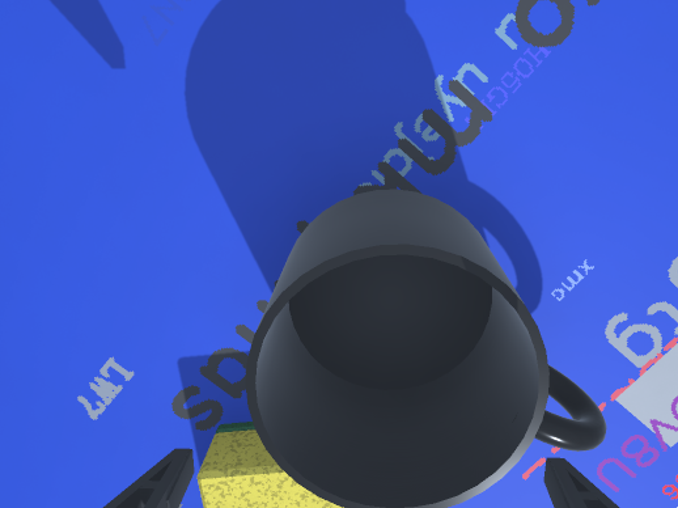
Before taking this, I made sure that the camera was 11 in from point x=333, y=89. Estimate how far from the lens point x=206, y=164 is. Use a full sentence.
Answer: The depth of point x=206, y=164 is 11.5 in.
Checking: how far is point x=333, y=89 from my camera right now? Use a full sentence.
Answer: Along the camera's viewing axis, point x=333, y=89 is 11 in out.
